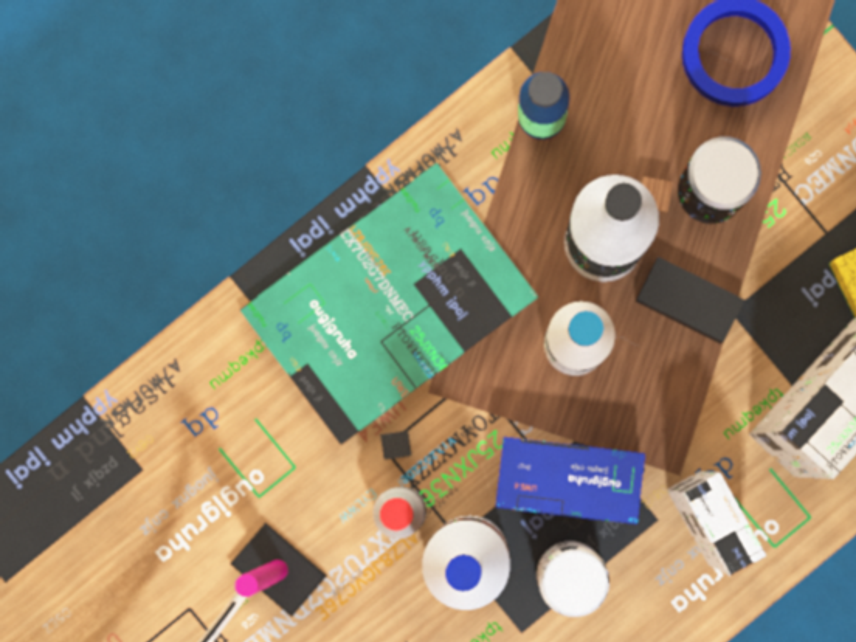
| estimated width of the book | 0.16 m |
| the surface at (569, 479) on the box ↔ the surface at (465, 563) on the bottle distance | 0.25 m |
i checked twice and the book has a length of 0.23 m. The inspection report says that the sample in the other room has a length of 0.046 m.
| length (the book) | 0.23 m |
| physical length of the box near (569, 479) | 0.13 m |
